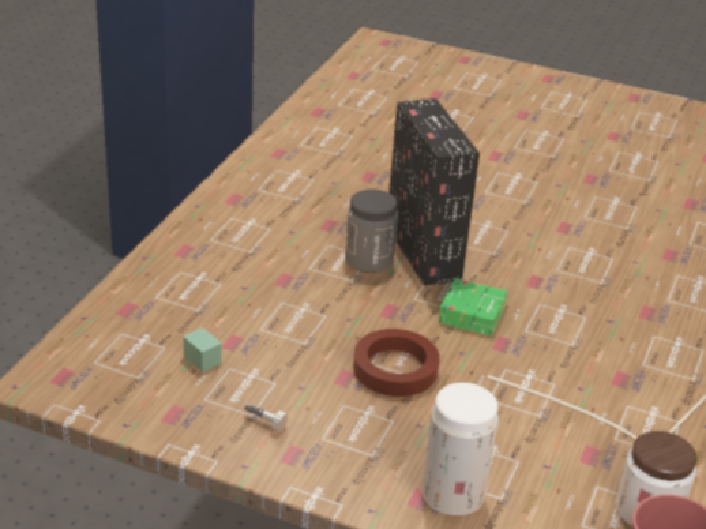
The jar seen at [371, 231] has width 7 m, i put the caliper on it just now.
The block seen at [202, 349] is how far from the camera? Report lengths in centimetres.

about 161 cm

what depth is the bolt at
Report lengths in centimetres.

about 153 cm

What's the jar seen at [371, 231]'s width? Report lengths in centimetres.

I think there's been a mix-up: it looks like 7 cm, not 7 m.

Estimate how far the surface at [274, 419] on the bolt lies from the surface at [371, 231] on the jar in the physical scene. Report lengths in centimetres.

about 36 cm

